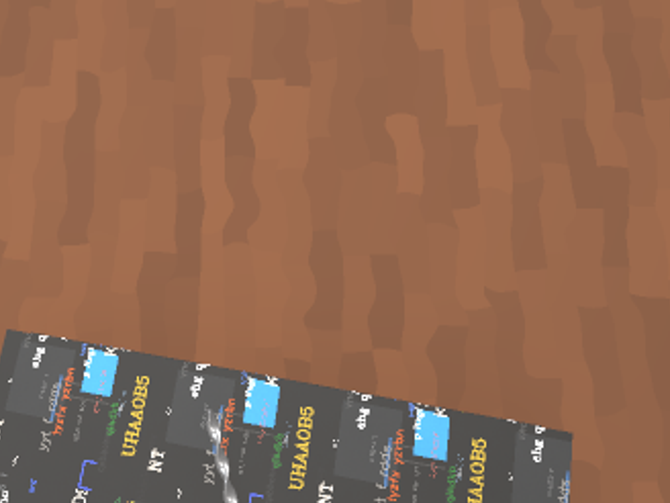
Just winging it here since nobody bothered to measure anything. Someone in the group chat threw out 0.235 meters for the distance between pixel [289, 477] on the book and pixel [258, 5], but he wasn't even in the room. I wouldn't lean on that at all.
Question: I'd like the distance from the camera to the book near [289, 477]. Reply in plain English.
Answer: The distance from the camera to the book near [289, 477] is 0.201 meters.

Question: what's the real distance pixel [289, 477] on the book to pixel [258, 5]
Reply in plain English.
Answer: The direct distance between pixel [289, 477] on the book and pixel [258, 5] works out to 0.172 meters.

